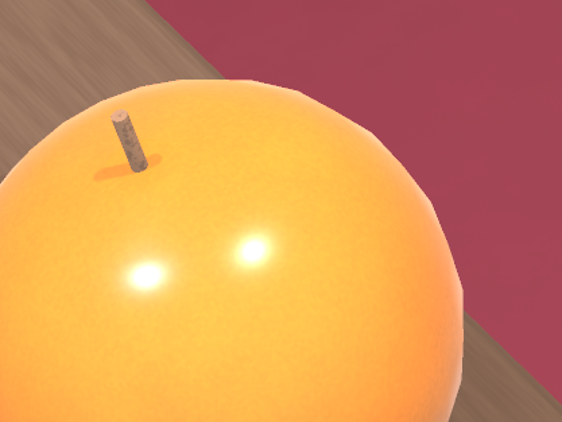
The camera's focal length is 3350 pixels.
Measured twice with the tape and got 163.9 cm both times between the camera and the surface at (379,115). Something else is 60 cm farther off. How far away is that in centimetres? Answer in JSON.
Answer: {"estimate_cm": 223.9}
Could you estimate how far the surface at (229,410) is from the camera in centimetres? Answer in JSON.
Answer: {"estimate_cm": 45.6}
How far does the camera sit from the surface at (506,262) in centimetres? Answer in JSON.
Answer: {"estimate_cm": 154.7}
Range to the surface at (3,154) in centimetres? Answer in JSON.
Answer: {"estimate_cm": 58.6}
